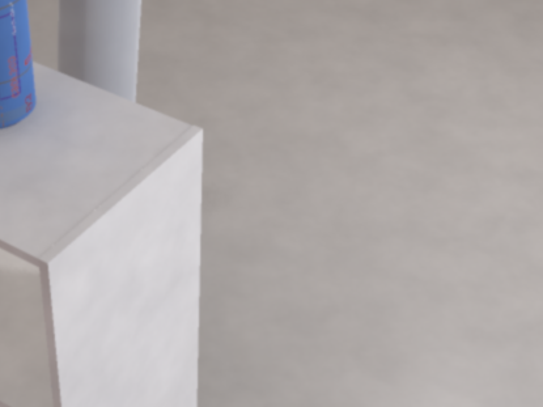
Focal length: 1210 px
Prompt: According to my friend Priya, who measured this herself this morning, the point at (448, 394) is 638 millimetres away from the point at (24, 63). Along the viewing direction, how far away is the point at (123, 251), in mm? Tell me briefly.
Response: 728 millimetres.

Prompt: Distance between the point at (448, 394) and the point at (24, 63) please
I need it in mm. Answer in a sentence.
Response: It comes to 638 millimetres.

